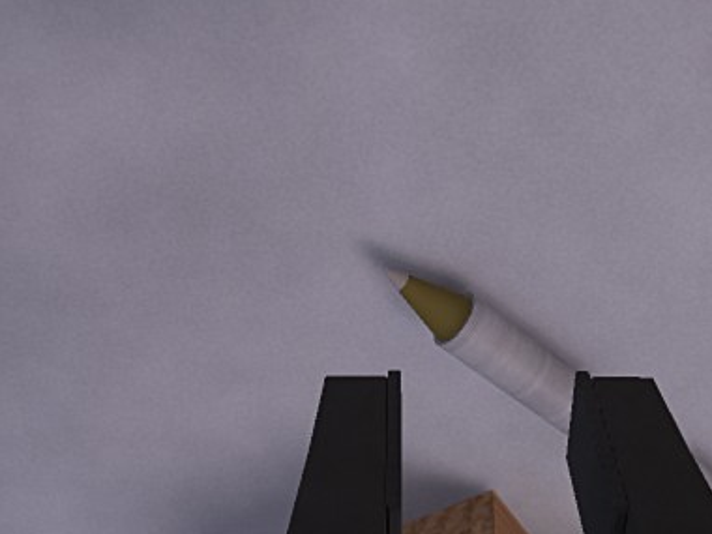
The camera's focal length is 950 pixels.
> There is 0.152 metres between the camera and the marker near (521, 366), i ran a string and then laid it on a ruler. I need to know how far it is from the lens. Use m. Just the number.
0.152
